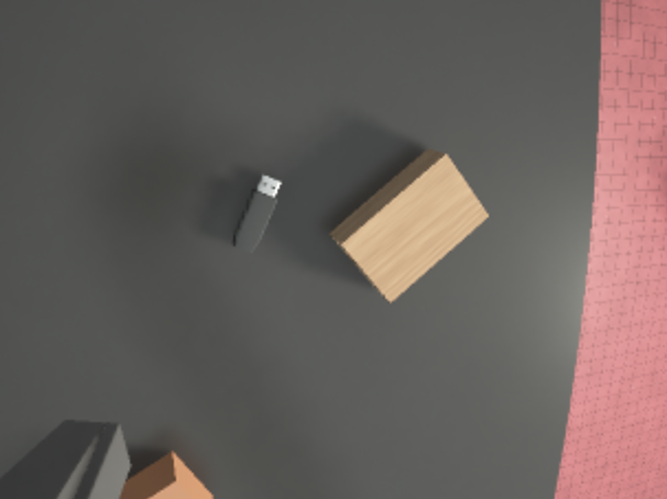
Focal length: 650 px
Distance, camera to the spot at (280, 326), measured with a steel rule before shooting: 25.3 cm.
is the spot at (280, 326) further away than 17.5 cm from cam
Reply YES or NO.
YES.

